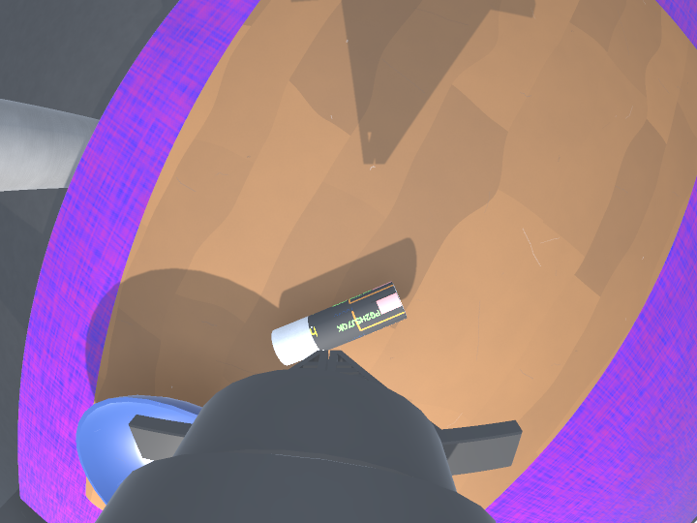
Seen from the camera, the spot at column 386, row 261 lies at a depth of 185 millimeters.
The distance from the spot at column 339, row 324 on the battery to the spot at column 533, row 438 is 179 millimeters.
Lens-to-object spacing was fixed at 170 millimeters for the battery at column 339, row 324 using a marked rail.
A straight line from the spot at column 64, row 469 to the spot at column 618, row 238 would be 539 millimeters long.
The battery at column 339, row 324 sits 170 millimeters from the camera.
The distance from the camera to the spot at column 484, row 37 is 159 millimeters.
